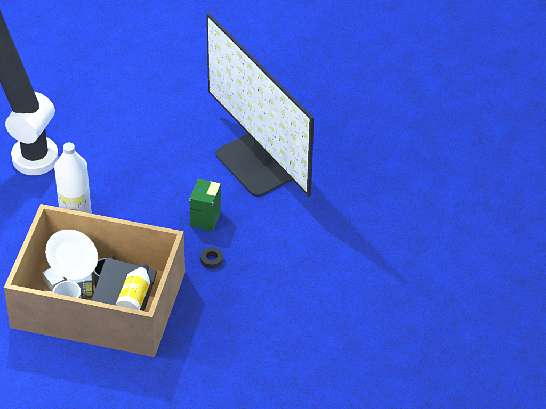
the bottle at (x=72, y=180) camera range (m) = 4.9
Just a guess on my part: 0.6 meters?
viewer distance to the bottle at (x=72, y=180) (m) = 4.9
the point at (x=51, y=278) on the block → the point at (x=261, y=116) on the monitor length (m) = 0.7
